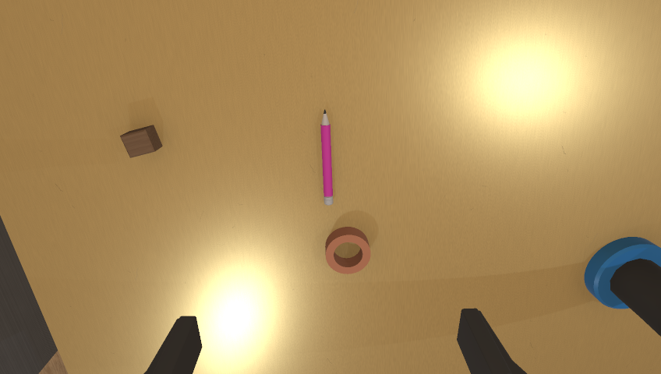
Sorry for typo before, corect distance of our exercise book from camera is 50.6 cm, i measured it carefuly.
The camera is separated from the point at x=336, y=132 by 38.7 cm.
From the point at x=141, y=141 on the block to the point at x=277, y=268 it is 19.9 cm.
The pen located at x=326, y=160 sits 38.7 cm from the camera.
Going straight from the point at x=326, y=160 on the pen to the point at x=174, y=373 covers 27.7 cm.
